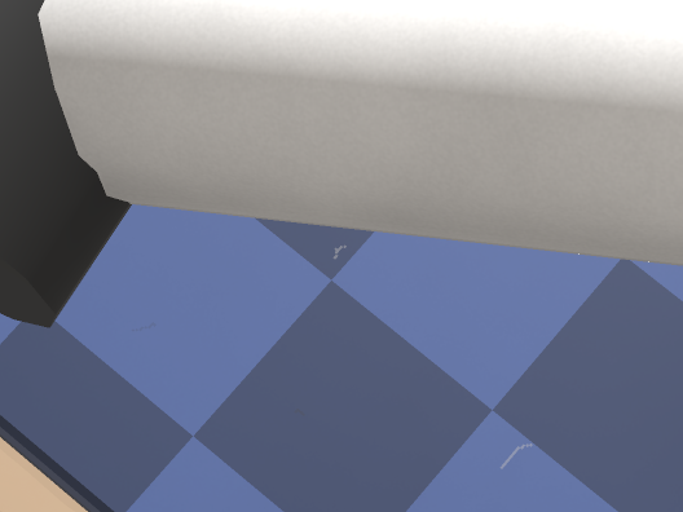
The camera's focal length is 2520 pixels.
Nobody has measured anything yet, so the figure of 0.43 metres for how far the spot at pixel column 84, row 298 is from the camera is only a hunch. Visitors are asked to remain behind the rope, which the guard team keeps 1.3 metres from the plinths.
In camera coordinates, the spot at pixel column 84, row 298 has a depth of 0.616 metres.
